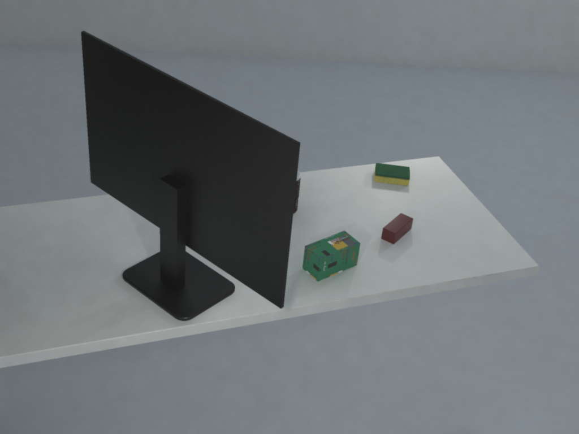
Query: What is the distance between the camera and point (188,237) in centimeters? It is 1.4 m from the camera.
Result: 140
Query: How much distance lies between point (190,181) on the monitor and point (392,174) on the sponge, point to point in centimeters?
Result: 61
